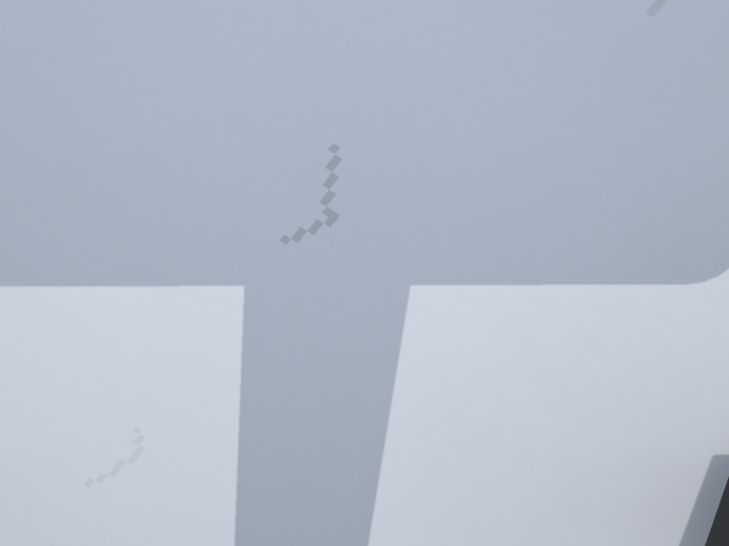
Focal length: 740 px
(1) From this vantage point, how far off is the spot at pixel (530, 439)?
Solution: 8 centimetres
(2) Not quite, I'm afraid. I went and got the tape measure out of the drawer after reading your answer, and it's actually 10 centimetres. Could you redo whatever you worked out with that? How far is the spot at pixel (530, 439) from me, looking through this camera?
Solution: 10 centimetres
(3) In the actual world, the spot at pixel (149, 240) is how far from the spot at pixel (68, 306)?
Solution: 1.4 centimetres
